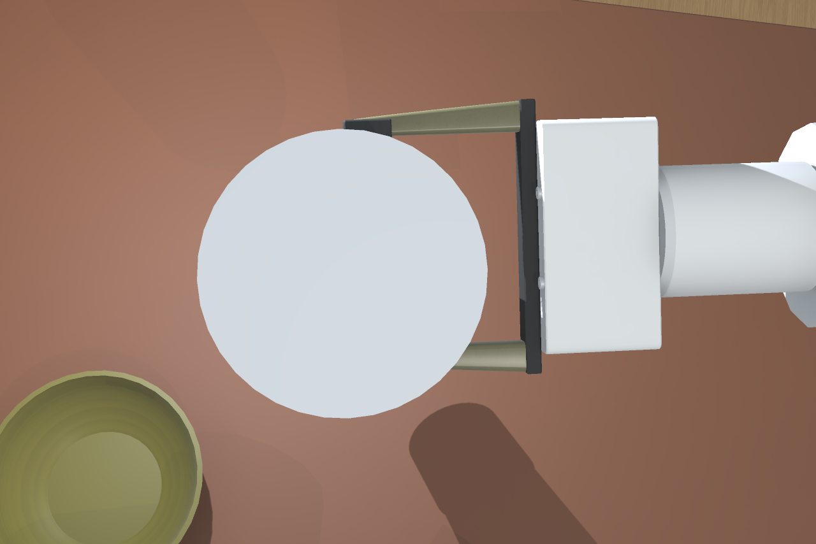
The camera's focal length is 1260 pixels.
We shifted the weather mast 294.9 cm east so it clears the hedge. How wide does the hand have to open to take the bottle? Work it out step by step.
Depth ~ 33.0 cm
Edge pixels: (213, 338), (472, 208)
Apparent size = sqrt((472 - 213)**2 + (338 - 208)**2) = 290 px
True size = depth * apparent size / focal length = 33.0 * 290 / 1260 = 7.6 cm
